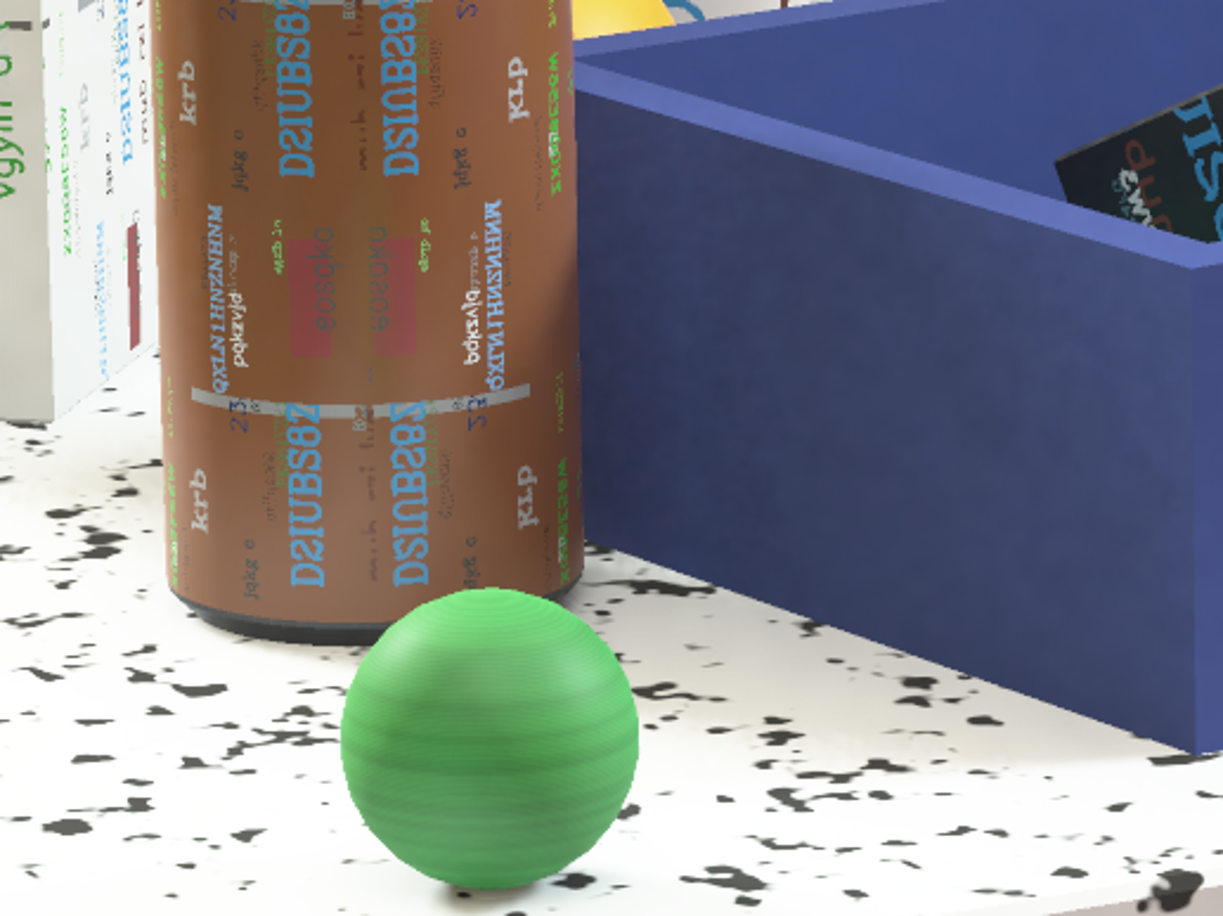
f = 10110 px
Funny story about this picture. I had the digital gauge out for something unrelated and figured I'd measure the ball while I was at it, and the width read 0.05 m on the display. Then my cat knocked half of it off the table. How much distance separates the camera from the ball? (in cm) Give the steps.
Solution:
Real size ≈ 5.0 cm (as stated)
Endpoints: (341, 739), (637, 739)
Apparent size = 637 - 341 = 296 px
Distance from the camera = focal length × real size / apparent size = 10110 × 5.0 / 296 = 170.8 cm
